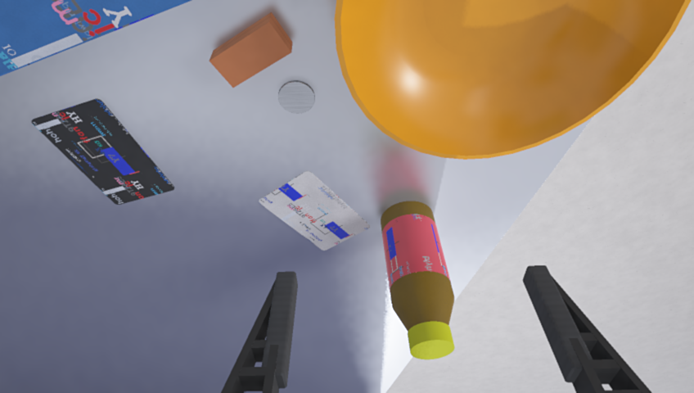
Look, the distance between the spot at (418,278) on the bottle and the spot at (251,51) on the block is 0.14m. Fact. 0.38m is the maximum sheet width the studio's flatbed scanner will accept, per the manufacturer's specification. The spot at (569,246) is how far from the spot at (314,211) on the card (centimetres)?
141.1
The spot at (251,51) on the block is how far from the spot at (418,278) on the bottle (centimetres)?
14
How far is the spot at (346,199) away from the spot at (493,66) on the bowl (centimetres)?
11.3
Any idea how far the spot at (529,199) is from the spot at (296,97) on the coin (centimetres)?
16.3
